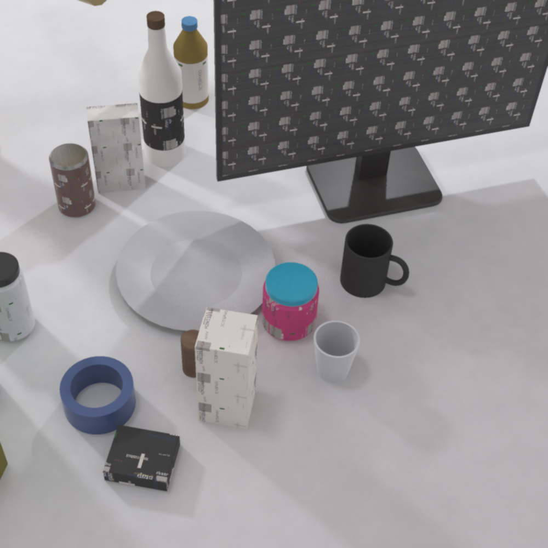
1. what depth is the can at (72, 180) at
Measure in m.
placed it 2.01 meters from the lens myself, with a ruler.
2.01 meters
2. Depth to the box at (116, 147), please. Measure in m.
2.06 meters
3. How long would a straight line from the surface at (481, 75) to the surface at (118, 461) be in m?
1.1 meters
